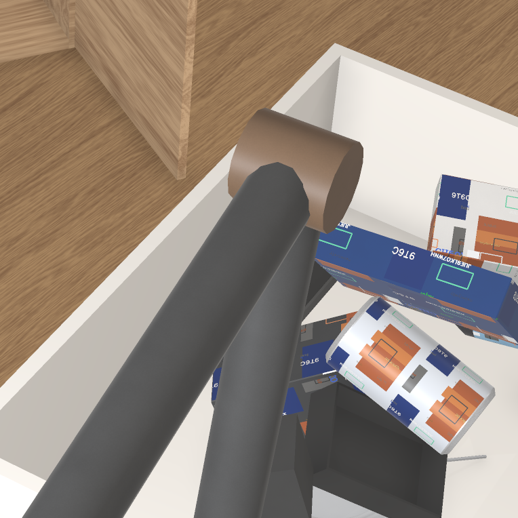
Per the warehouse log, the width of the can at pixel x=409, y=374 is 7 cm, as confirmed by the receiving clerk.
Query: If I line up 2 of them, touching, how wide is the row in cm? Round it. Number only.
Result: 14
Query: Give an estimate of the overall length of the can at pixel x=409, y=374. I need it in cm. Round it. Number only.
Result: 13
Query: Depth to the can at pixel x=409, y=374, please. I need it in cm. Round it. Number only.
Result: 183
